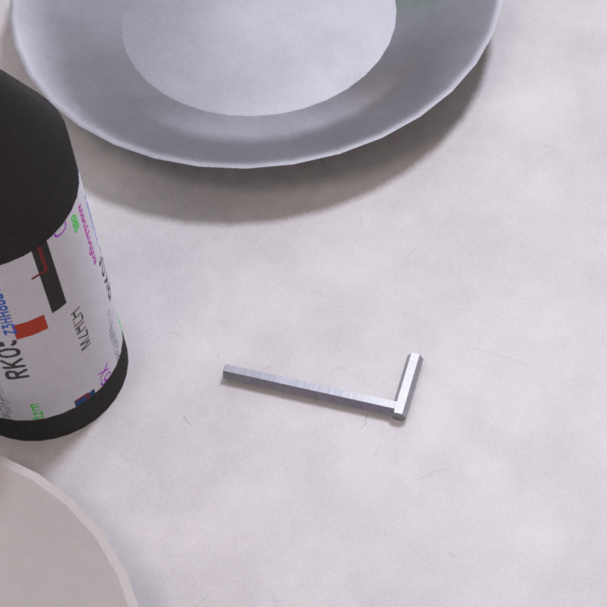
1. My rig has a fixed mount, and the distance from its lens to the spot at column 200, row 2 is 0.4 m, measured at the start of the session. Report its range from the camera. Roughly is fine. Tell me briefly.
0.4 m.
